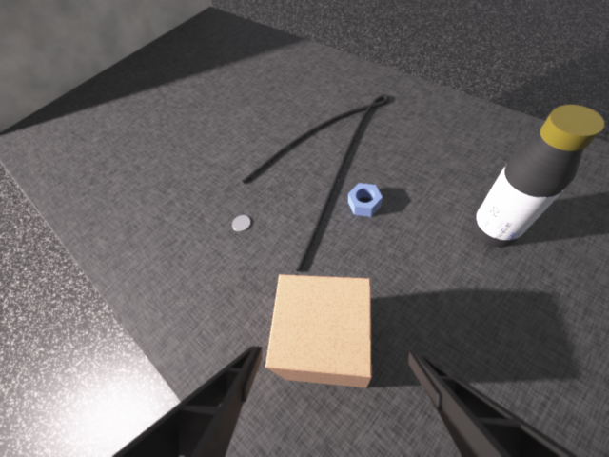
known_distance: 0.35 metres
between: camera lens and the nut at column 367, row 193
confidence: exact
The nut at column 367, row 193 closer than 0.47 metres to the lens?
Yep.

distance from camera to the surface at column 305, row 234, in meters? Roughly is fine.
The camera is 0.34 metres from the surface at column 305, row 234.

